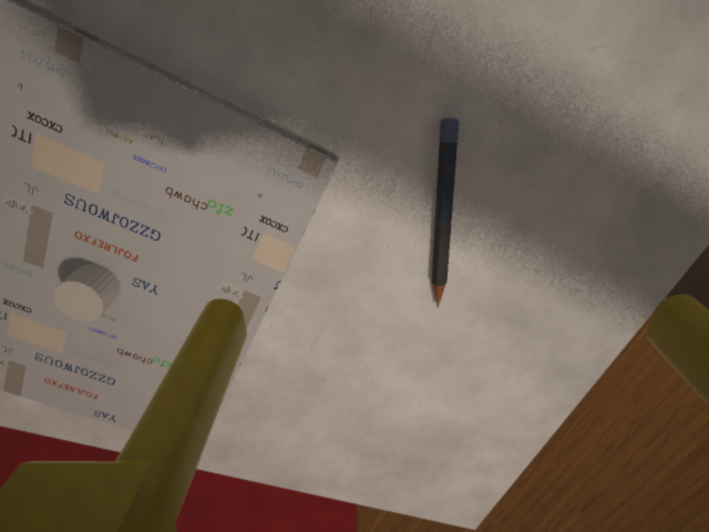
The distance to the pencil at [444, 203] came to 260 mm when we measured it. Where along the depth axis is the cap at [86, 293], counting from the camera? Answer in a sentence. The camera sees the cap at [86, 293] at a depth of 258 mm.
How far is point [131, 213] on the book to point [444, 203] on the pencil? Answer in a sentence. Between point [131, 213] on the book and point [444, 203] on the pencil, the distance is 190 mm.
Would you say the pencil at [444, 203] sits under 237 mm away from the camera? No
